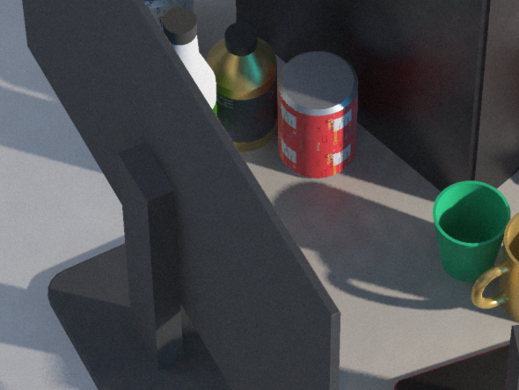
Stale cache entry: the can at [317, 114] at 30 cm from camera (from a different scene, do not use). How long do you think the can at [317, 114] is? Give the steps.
Depth ≈ 278.7 cm
Edges: (317, 51), (317, 178)
Size in the image = 178 − 51 = 127 px
Focal length ≈ 2990 px
Physical size = depth × size in the image ÷ focal length = 278.7 × 127 ÷ 2990 = 11.8 cm
